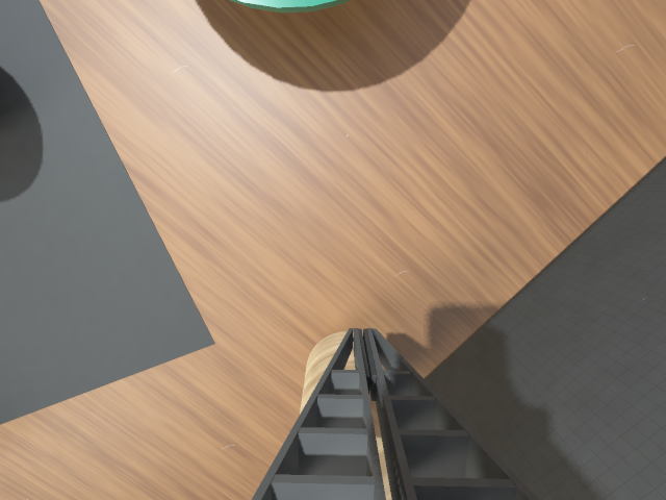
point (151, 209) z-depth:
169 millimetres
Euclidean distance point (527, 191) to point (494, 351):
377 millimetres
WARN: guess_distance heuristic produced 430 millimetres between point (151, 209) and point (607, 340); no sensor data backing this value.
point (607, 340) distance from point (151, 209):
462 millimetres
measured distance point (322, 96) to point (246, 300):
117 millimetres
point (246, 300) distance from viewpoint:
179 millimetres
